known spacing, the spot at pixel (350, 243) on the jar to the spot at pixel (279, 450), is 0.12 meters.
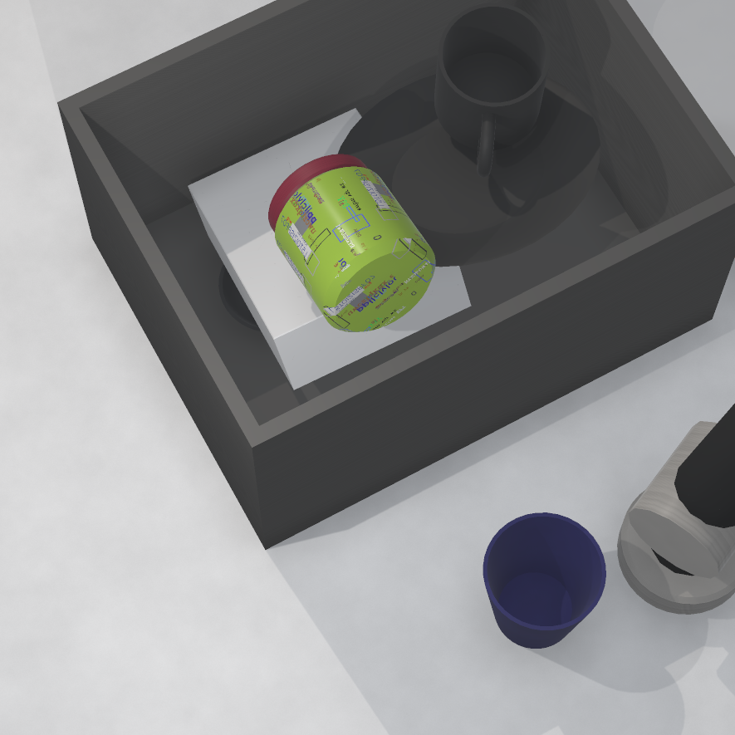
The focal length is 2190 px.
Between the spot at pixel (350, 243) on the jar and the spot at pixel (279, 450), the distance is 0.12 meters.
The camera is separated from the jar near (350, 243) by 1.2 meters.
